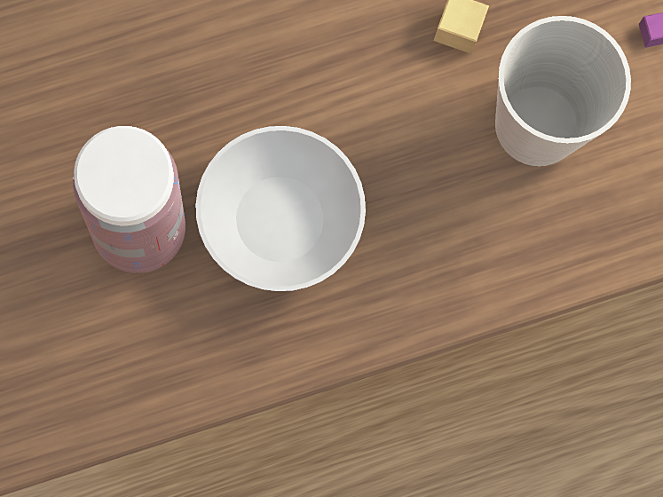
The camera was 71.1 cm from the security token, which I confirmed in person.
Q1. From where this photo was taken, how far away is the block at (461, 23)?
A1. It's roughly 115.7 cm from the lens.

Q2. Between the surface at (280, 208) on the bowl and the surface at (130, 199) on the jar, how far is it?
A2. Approximately 17.3 cm.

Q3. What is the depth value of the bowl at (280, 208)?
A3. Approximately 114.9 cm.

